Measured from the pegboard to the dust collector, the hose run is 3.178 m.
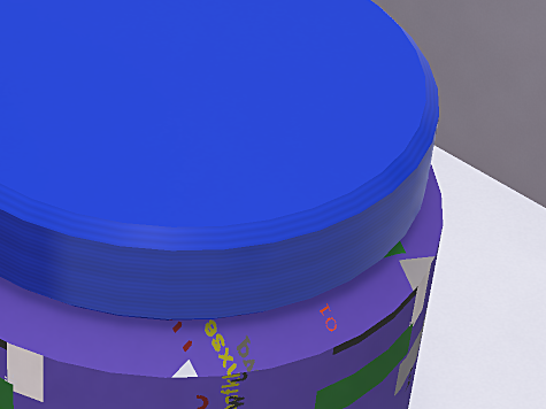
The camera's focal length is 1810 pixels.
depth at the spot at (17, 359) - 0.227 m.
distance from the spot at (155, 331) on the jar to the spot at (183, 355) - 0.005 m.
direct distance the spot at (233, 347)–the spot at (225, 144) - 0.026 m.
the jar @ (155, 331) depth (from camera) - 0.225 m.
